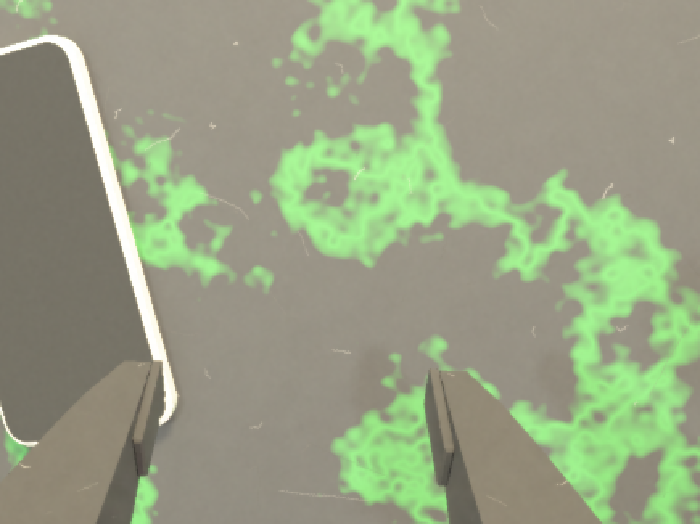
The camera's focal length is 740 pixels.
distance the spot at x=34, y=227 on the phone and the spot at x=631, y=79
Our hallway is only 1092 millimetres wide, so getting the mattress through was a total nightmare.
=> 205 millimetres
